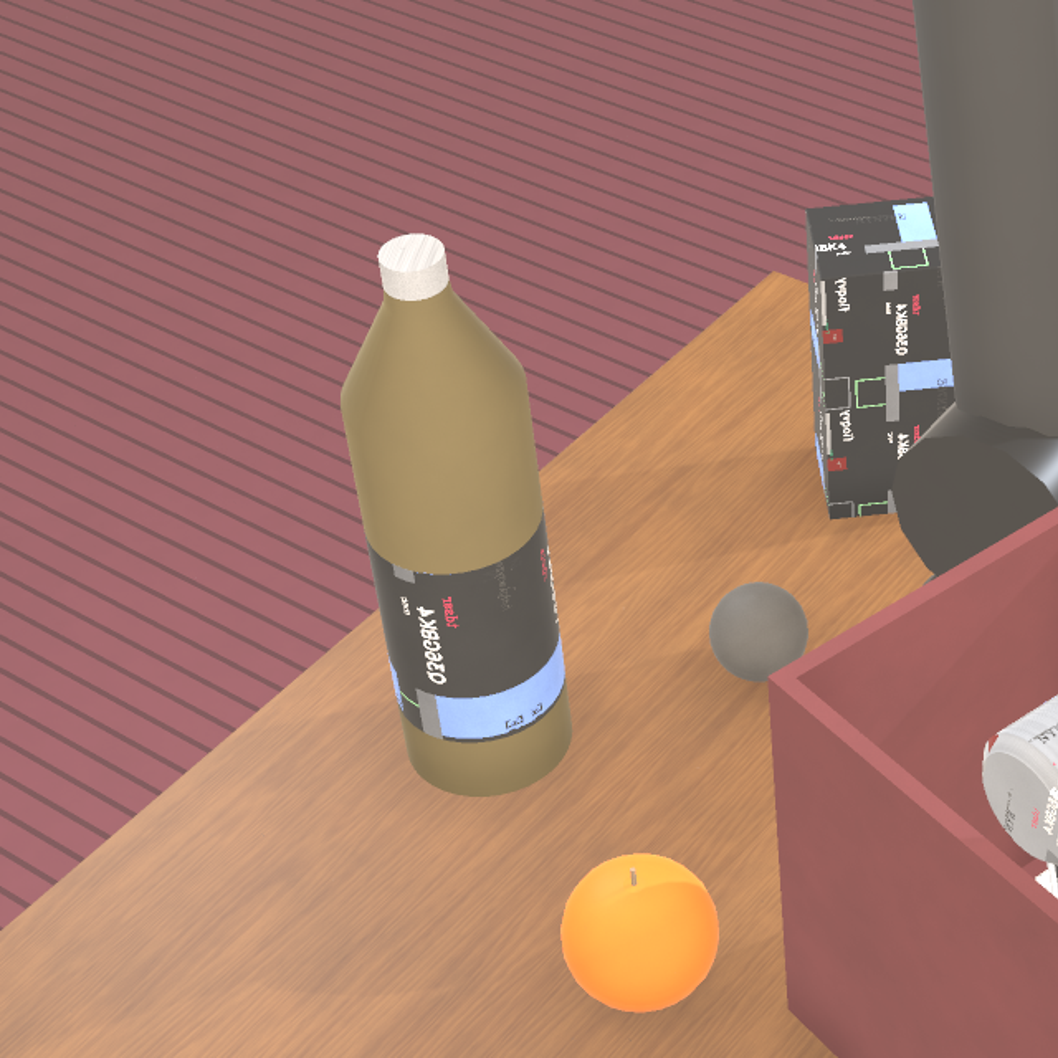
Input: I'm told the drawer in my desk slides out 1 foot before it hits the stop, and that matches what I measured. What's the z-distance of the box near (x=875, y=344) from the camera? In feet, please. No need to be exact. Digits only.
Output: 5
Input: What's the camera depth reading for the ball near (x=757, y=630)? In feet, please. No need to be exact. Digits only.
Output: 4
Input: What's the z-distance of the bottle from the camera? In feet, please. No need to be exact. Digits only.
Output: 4
